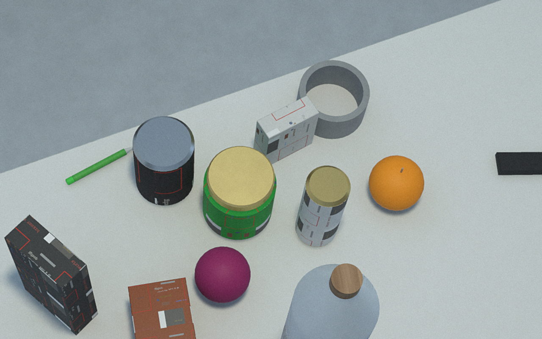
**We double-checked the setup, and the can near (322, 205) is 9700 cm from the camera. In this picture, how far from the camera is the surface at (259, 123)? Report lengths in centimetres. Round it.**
130 cm

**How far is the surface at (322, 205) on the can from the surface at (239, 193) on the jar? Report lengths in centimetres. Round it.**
10 cm

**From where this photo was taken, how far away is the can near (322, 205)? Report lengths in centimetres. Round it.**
9700 cm can't be right. It looks like about 121 cm.

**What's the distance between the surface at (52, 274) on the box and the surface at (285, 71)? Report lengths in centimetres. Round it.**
126 cm

